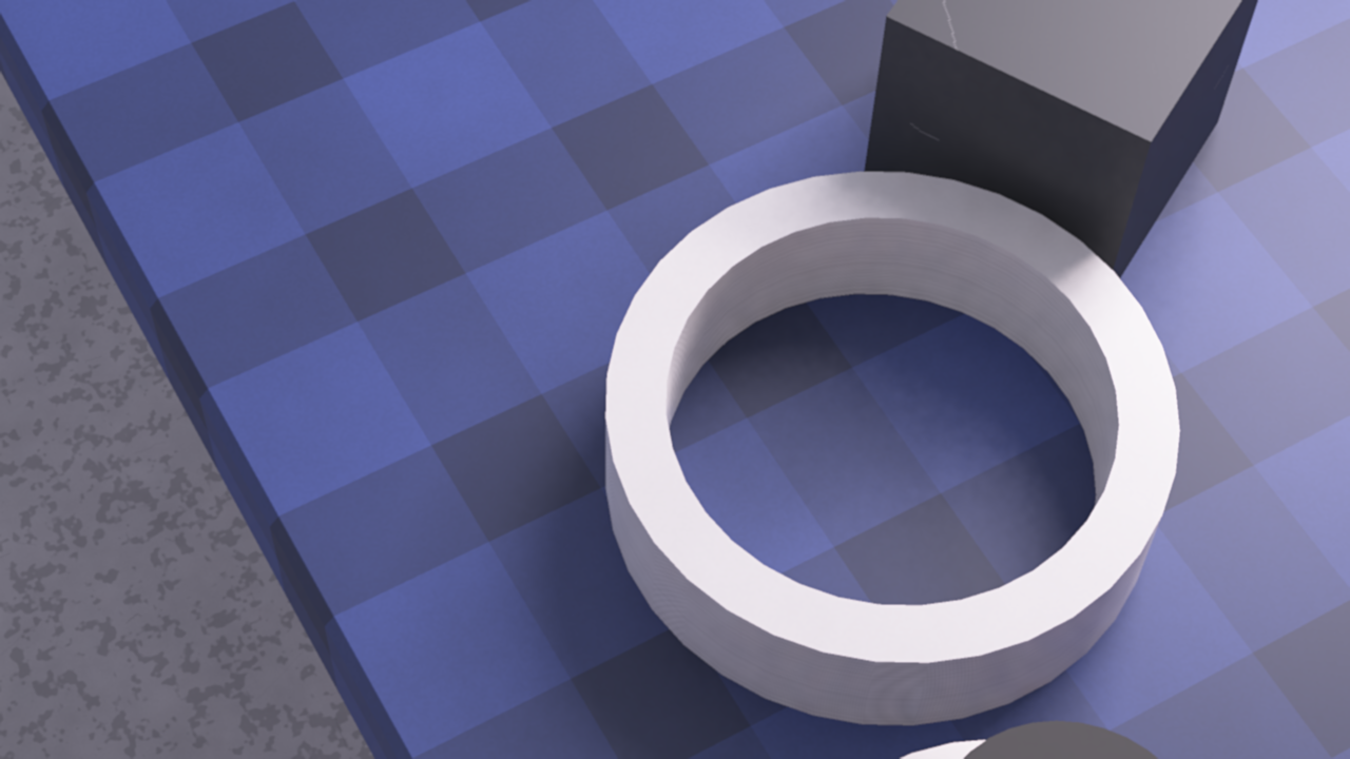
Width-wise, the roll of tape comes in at 9.5 centimeters.
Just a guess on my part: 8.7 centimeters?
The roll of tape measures 9.5 centimeters across.
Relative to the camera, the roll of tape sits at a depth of 46.1 centimeters.
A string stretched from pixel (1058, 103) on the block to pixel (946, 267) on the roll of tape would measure 4.1 centimeters.
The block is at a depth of 43.5 centimeters.
